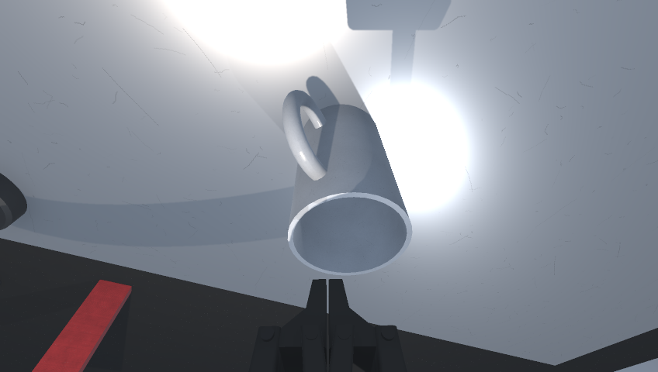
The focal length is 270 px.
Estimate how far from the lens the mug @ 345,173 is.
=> Roughly 141 millimetres
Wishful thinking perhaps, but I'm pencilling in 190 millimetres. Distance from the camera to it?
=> Roughly 141 millimetres
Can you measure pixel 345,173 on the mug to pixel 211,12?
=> Roughly 144 millimetres
